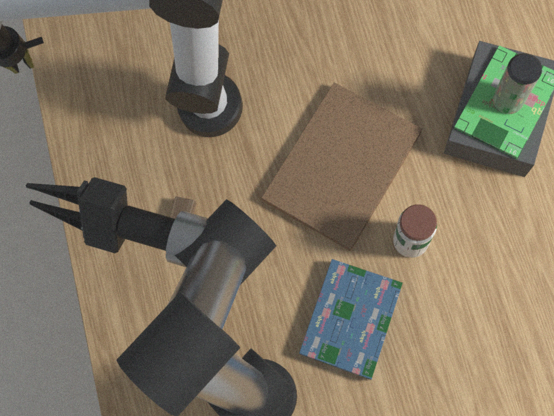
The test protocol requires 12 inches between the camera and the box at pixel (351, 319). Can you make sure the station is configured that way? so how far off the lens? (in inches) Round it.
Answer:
52
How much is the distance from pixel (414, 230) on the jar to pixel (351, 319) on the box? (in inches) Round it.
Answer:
8
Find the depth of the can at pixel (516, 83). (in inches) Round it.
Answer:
47
